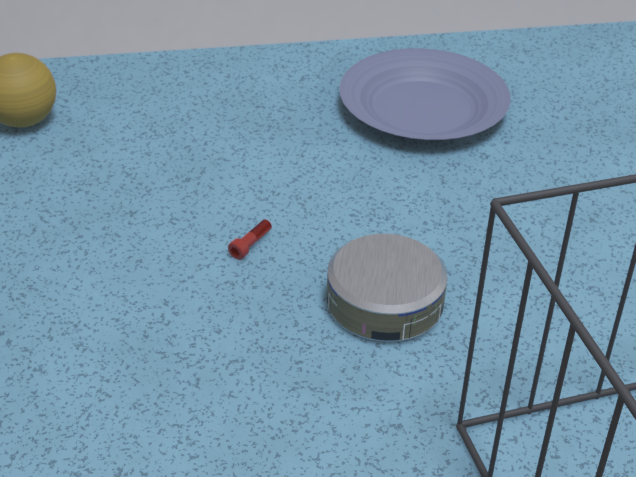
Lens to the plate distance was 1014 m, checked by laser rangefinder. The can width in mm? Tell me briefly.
83 mm wide.
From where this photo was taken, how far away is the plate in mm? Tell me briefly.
Roughly 1014 mm. The 1014 m figure must have the wrong number or unit.
